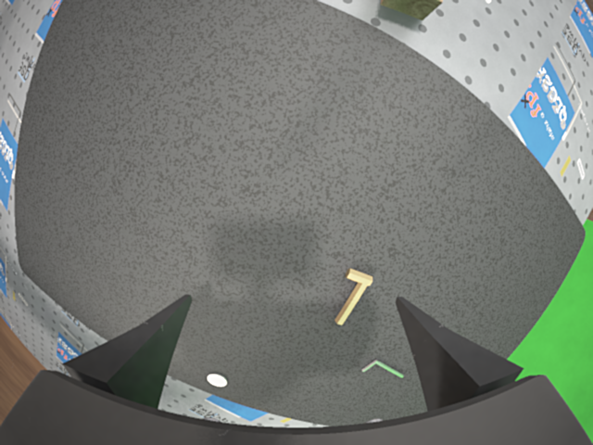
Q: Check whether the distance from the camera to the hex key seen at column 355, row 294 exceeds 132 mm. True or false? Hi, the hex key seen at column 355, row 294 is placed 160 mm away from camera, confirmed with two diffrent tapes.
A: True
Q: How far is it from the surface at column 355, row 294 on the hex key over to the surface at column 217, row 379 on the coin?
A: About 152 mm
